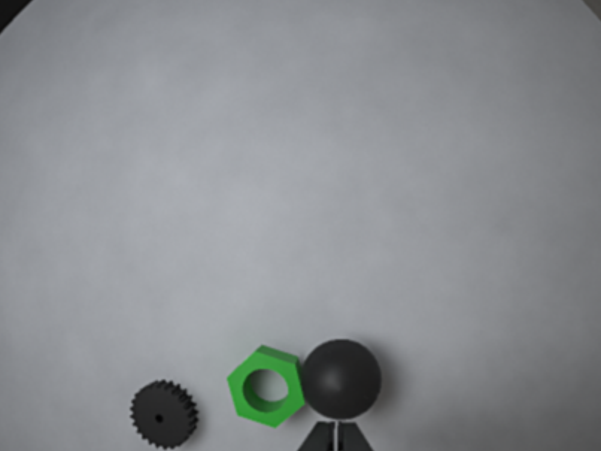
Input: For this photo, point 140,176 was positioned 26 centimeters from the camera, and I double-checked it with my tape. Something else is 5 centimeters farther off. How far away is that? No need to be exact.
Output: 31 centimeters
